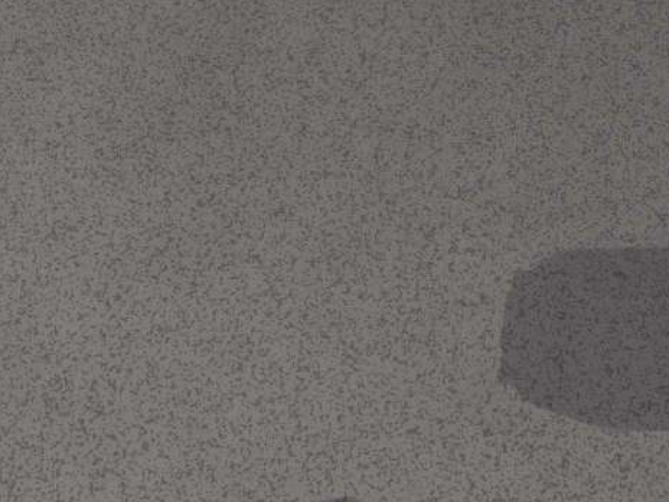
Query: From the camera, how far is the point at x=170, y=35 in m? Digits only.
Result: 0.402
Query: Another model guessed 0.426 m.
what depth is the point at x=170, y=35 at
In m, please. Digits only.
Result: 0.402
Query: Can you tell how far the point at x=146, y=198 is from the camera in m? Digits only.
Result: 0.376
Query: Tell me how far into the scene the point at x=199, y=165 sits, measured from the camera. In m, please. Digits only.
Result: 0.379
